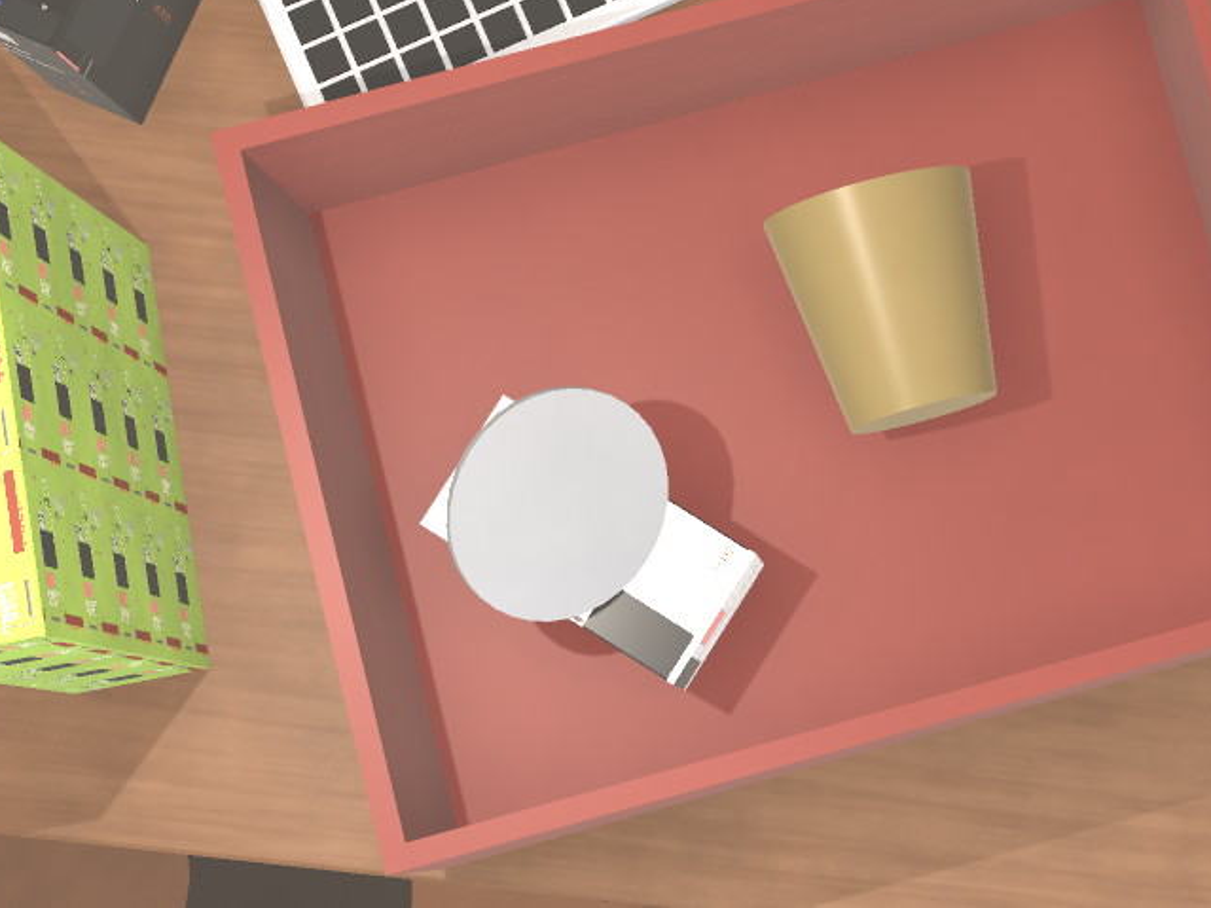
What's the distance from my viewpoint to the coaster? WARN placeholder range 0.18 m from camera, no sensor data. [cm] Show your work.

True span ~ 9.6 cm
Edges: (473, 588), (642, 419)
Span in pixels = sqrt((642 - 473)**2 + (588 - 419)**2) = 239 px
Focal length ~ 3830 px
Distance from the camera = focal length * true span / span in pixels = 3830 * 9.6 / 239 = 153.8 cm
